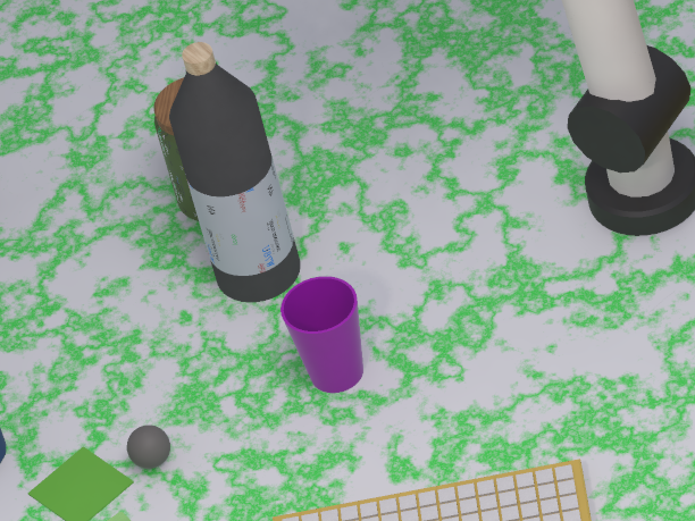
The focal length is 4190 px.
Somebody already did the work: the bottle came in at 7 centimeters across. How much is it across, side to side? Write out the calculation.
Physical span = 7.0 cm (given)
No estimate is needed, so the answer is 7.0 cm.
